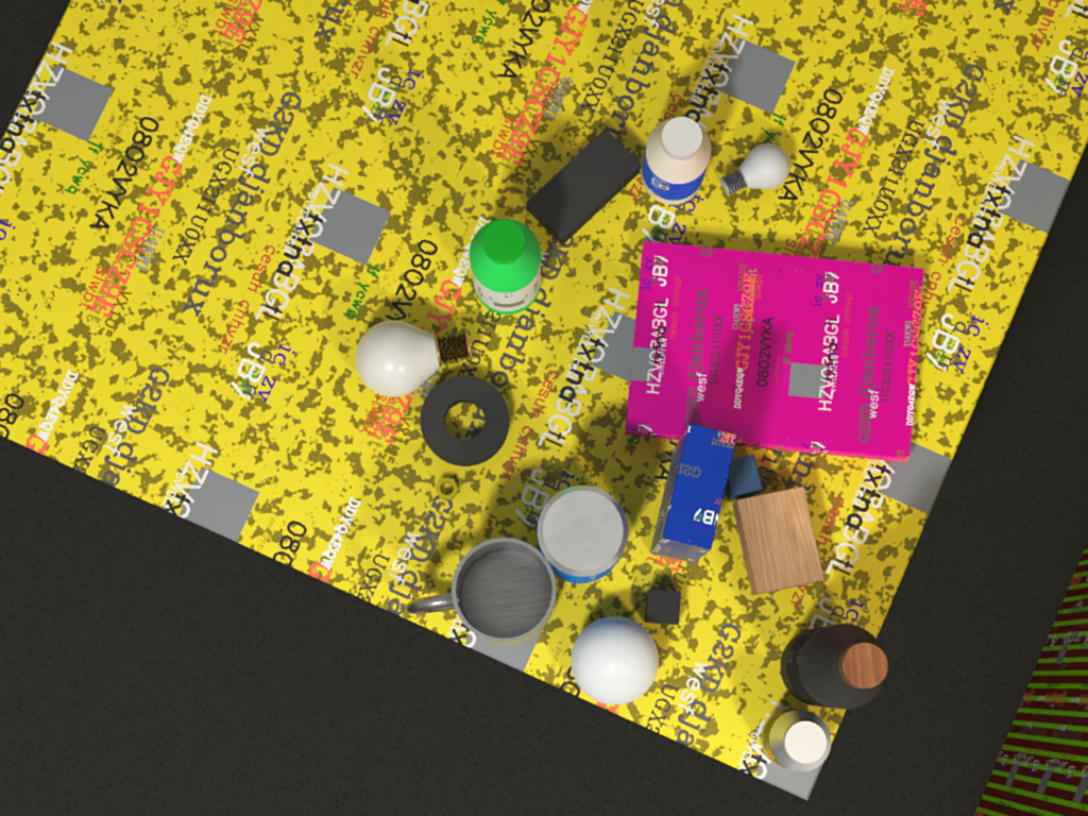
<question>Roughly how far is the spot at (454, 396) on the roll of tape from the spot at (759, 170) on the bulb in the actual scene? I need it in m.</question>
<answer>Straight line: 0.3m.</answer>
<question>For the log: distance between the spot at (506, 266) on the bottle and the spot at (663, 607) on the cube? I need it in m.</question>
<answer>Roughly 0.29m in a straight line.</answer>
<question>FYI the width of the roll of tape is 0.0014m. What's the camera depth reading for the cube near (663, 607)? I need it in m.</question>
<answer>1.57m from the camera.</answer>
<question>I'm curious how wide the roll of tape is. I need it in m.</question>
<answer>I think there's been a mix-up: it looks like 0.07m, not 0.0014m.</answer>
